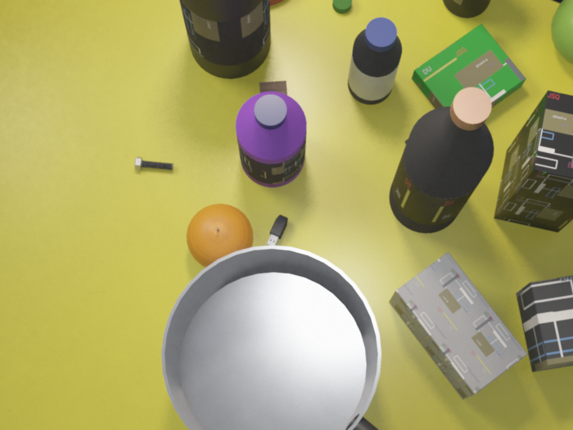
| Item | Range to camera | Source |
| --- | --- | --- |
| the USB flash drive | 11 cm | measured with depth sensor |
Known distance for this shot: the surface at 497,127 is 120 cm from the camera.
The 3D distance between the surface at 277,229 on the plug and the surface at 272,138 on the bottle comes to 13 cm.
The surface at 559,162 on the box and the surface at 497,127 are 22 cm apart.
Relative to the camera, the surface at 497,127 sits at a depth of 120 cm.
